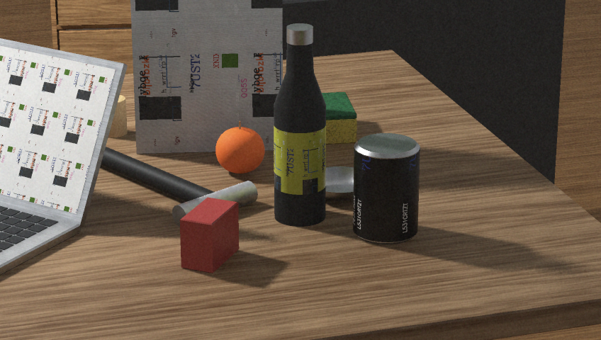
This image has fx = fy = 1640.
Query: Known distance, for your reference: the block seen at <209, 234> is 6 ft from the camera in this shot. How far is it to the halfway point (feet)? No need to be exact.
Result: 3
